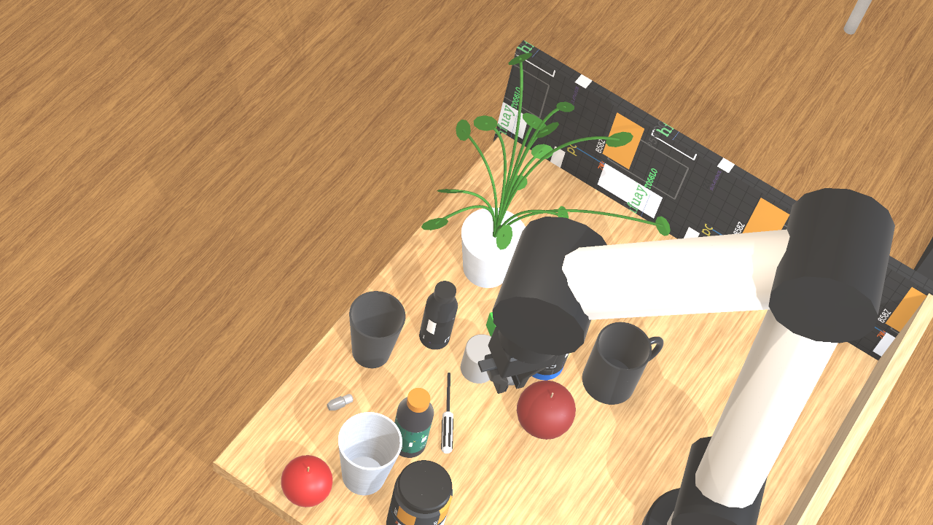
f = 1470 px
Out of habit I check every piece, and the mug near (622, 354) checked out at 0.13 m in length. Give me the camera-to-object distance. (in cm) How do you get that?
Actual size = 13.0 cm (given)
Opposite edges: (599, 401), (637, 326)
Size in the image = √((637 − 599)² + (401 − 326)²) = 84 px
Distance = focal length × actual size ÷ size in the image = 1470 × 13.0 ÷ 84 = 227.5 cm
